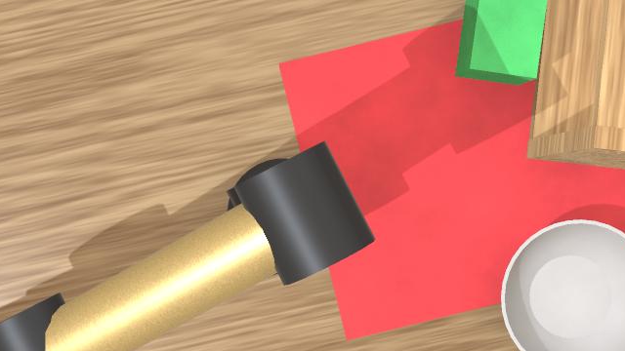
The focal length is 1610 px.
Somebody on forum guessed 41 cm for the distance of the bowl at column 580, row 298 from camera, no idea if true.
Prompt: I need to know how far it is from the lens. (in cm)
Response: 134

